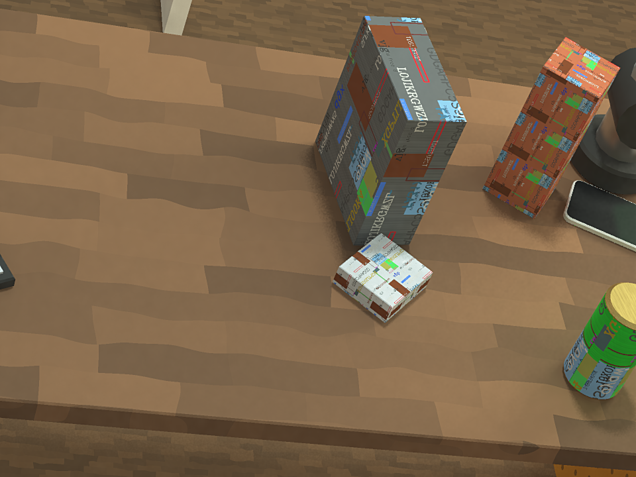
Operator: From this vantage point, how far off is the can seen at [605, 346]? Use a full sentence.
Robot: The distance from the camera to the can seen at [605, 346] is 1.75 m.
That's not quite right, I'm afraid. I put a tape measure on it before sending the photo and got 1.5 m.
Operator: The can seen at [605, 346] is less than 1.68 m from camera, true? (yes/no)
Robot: yes
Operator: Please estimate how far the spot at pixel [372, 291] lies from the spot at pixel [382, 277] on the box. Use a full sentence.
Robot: A string stretched from the spot at pixel [382, 277] on the box to the spot at pixel [372, 291] would measure 0.02 m.
